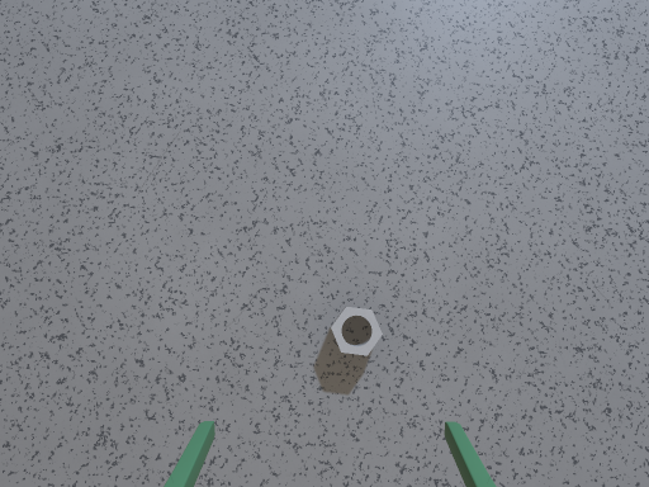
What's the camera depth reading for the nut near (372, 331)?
0.16 metres

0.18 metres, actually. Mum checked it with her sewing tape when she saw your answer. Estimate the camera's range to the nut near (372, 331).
0.18 metres

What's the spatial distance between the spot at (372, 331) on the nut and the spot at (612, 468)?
0.13 metres

